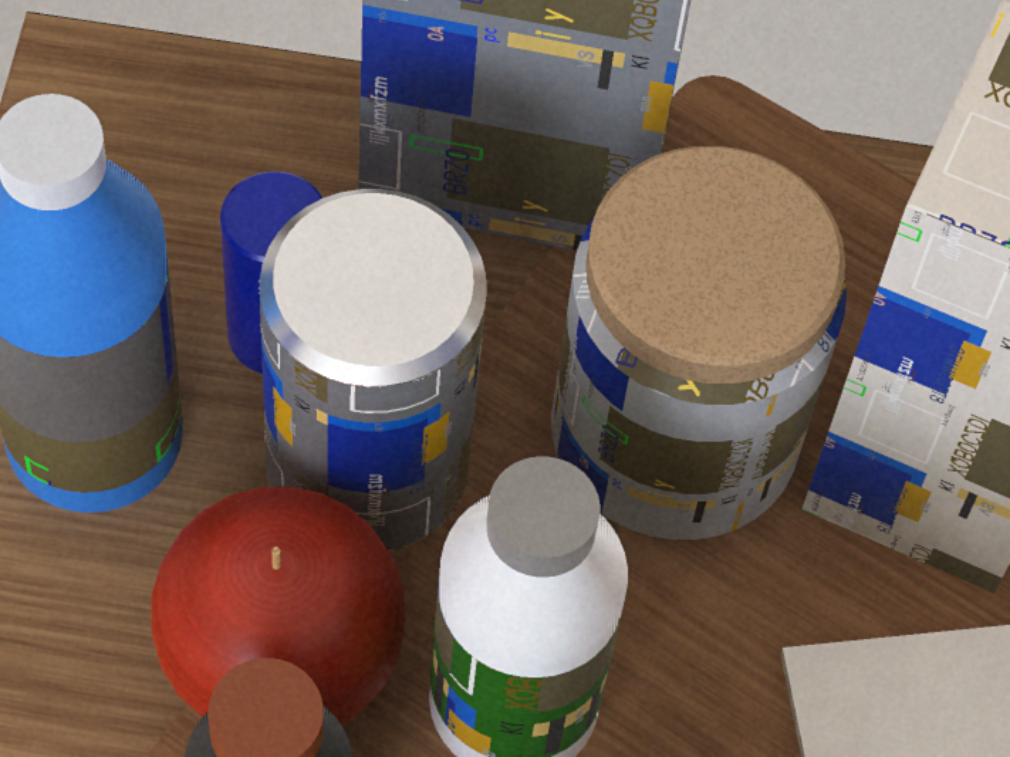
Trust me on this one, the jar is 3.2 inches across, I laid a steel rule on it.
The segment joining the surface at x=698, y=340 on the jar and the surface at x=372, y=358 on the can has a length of 3.8 inches.
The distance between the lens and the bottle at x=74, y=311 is 32.1 inches.
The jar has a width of 3.2 inches.
